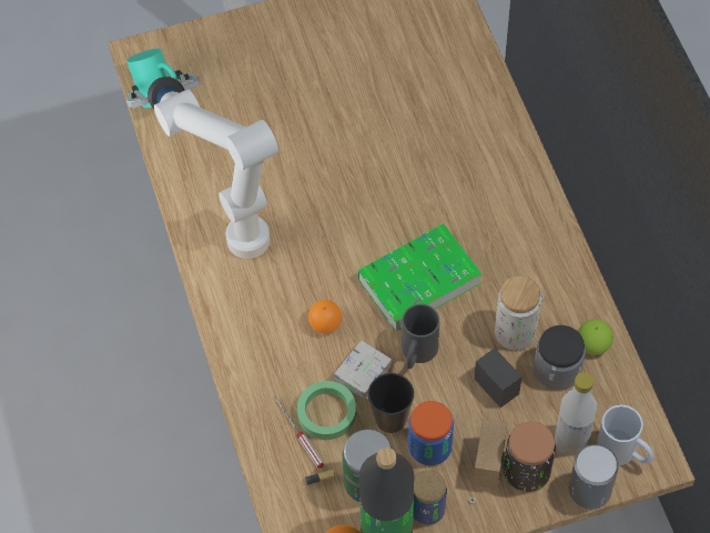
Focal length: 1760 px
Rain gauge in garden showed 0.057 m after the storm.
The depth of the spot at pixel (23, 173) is 4.3 m.
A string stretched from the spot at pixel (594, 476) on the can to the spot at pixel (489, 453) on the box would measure 0.2 m.
